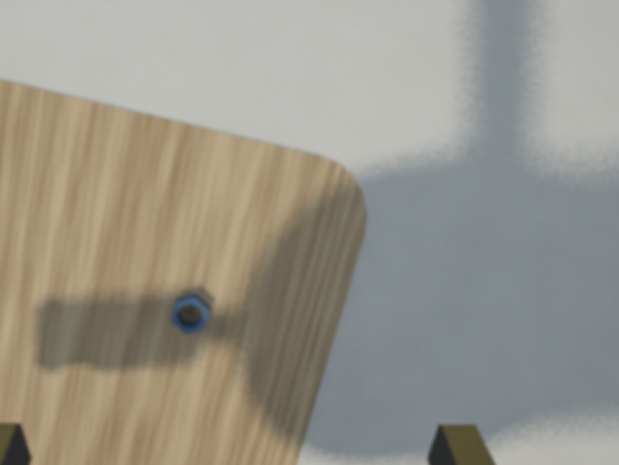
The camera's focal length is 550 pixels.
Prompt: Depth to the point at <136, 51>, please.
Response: 0.137 meters

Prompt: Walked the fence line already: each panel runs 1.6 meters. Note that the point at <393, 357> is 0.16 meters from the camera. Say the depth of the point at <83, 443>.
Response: 0.151 meters

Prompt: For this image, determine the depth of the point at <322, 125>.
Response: 0.144 meters

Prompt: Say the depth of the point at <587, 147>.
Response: 0.156 meters

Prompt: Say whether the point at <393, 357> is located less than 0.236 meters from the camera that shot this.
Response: Yes

